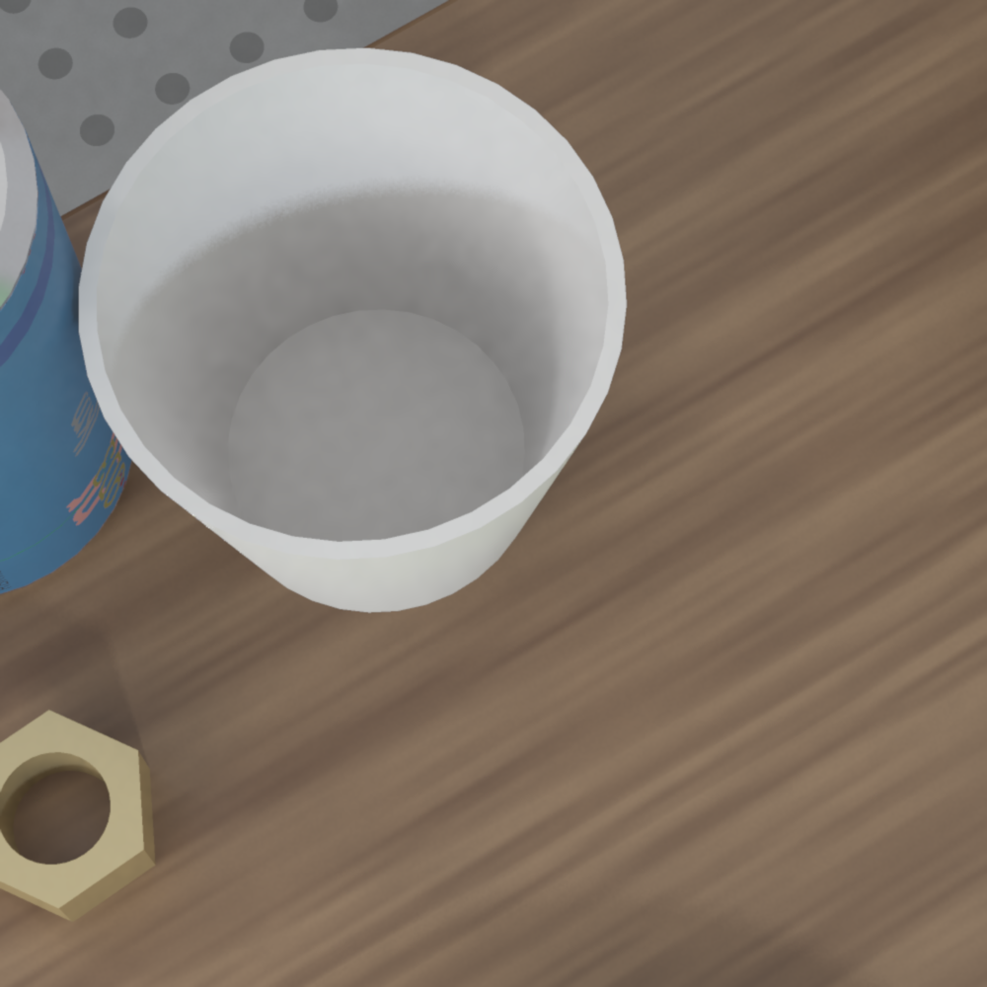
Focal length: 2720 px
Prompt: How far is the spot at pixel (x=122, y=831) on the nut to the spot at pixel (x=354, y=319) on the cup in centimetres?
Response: 11.3 cm

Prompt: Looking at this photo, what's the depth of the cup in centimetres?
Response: 54.2 cm

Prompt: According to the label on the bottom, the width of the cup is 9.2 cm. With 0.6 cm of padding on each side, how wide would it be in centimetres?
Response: 10.4 cm

